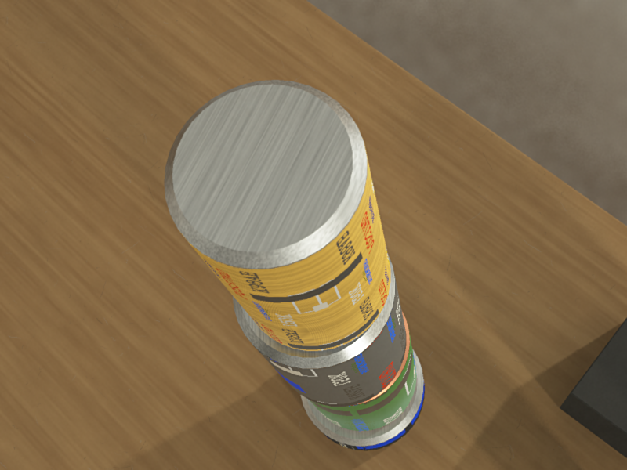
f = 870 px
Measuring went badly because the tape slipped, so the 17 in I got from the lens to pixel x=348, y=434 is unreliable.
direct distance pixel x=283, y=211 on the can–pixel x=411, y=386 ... 12.1 in.
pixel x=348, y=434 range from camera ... 22.7 in.
